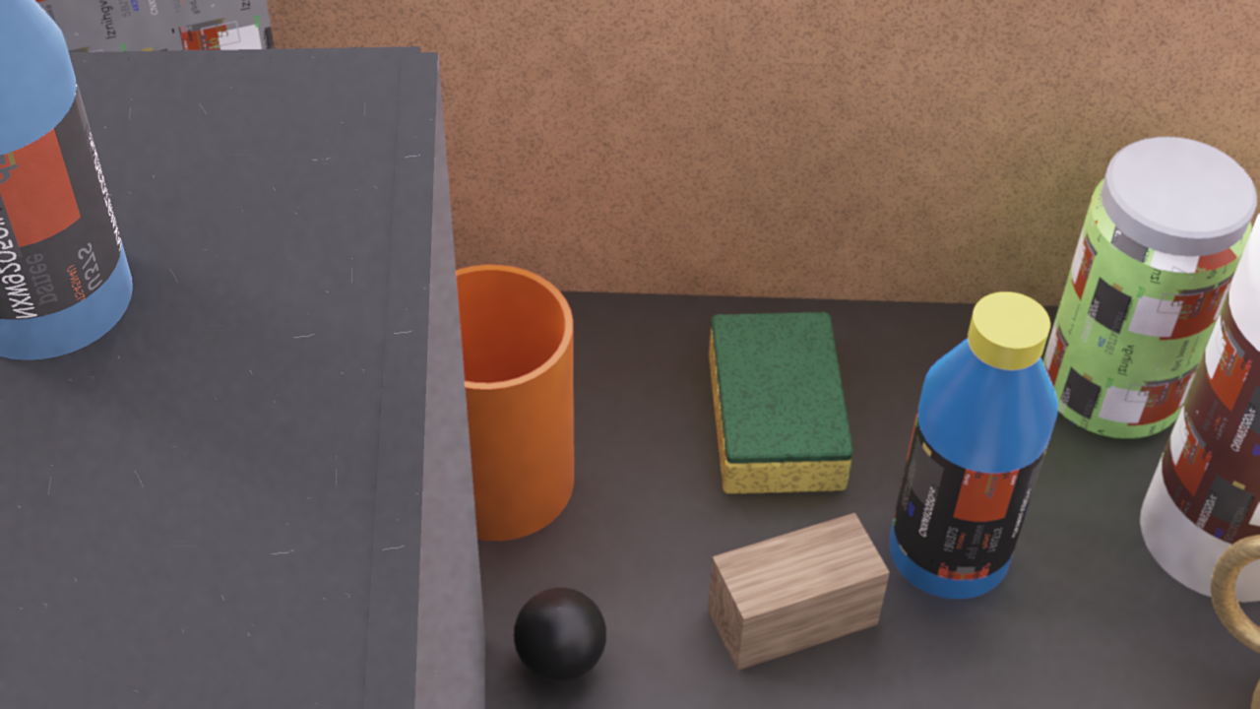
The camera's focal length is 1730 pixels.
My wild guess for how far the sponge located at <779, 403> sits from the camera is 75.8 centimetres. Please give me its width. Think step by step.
Distance from the camera ≈ 81.4 cm
Opposite edges: (714, 409), (842, 395)
Apparent size = √((842 - 714)² + (409 - 395)²) = 129 px
True size = distance from the camera × apparent size / focal length = 81.4 × 129 / 1730 = 6.1 cm
